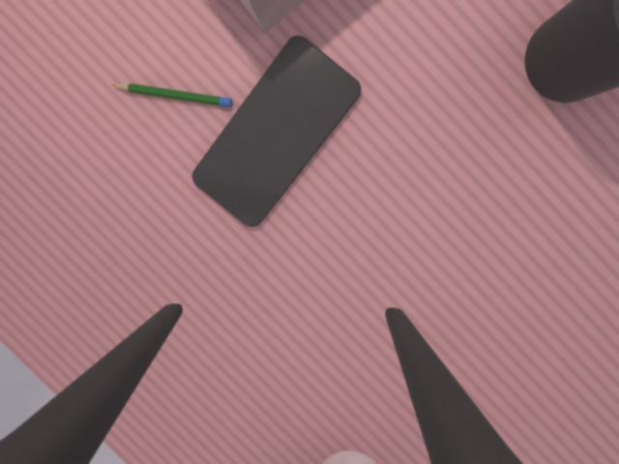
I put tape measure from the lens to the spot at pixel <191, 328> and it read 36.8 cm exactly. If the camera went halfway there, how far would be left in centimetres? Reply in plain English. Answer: That comes to 18.4 cm.
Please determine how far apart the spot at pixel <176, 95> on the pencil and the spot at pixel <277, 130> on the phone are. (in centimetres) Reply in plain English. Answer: Straight line: 9.3 cm.
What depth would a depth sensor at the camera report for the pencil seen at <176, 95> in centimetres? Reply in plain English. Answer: Depth: 33.4 cm.
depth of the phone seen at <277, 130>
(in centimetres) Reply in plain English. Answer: That's 33.1 cm.
